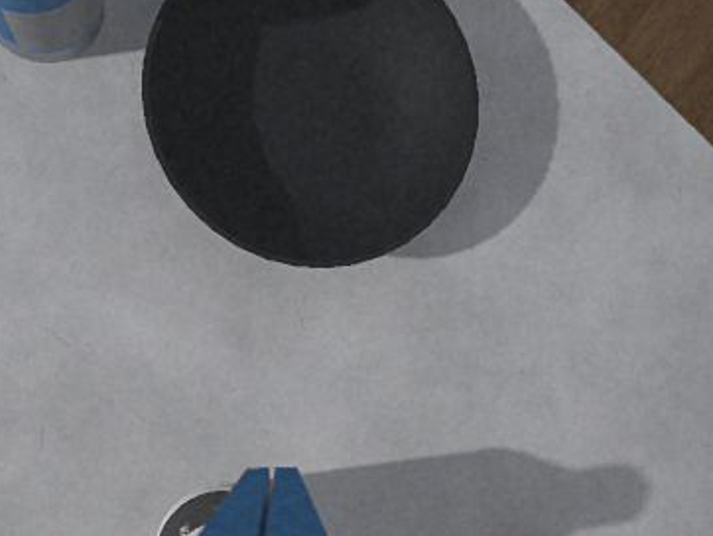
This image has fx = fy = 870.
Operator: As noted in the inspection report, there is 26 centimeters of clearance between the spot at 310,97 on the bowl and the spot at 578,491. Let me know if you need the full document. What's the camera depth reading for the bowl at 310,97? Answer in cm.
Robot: 45.9
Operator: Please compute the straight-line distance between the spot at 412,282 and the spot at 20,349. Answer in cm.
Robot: 20.1
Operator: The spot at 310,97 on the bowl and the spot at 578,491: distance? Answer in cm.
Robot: 26
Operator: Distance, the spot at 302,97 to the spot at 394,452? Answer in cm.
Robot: 19.2
